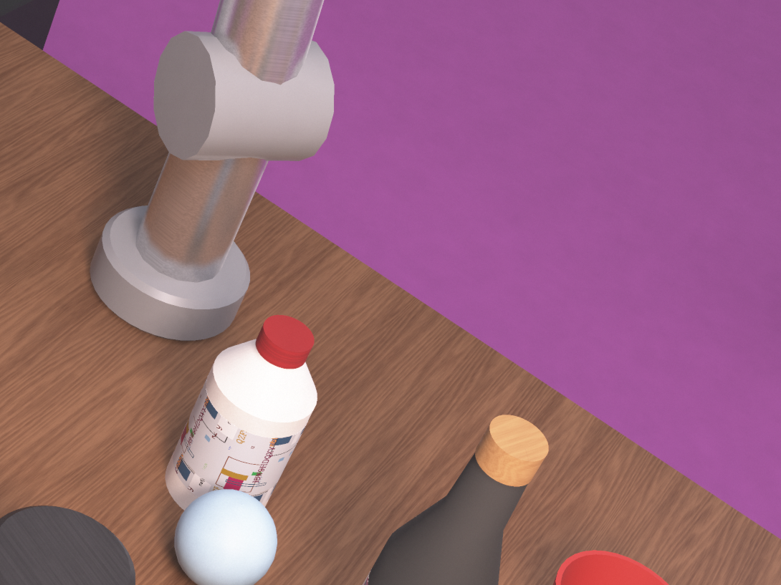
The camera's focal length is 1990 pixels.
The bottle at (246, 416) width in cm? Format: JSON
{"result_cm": 6.1}

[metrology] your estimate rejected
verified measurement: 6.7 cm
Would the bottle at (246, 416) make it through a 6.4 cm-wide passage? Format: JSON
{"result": false}

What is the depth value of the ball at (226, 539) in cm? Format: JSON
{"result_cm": 117.8}

